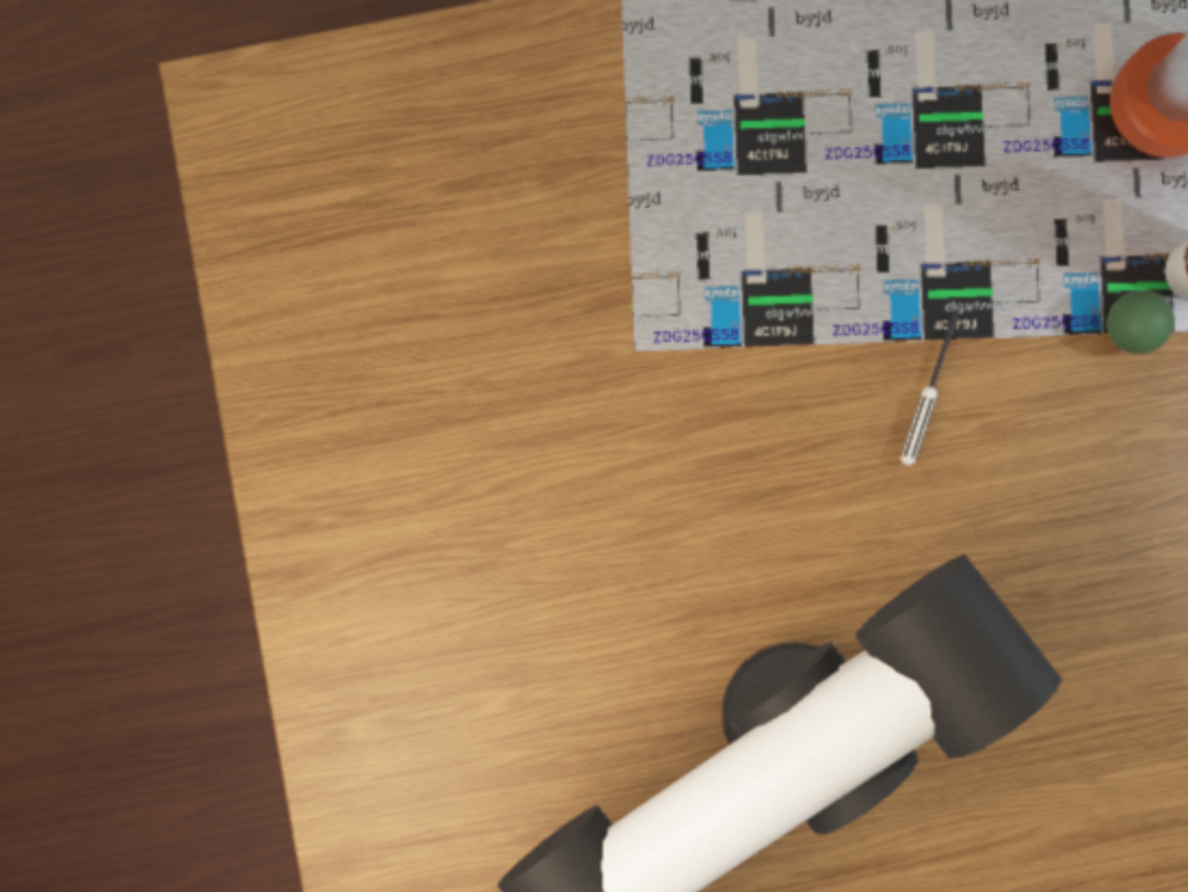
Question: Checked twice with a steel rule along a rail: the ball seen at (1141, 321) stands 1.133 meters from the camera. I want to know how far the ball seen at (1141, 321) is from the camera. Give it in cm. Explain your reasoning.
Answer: Distance from the camera = 113.3 cm (from the question)
So the depth is 113.3 cm.
